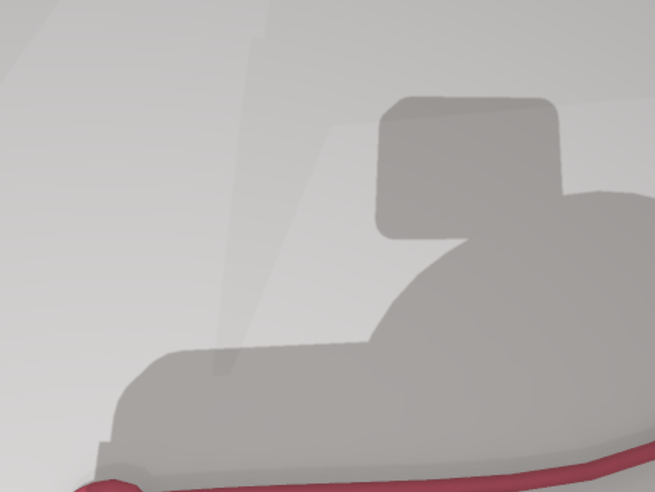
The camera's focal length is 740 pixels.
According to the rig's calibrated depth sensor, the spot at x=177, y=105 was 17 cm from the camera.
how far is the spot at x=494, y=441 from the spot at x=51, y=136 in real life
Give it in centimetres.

11

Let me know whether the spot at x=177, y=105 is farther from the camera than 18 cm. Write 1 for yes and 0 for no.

0

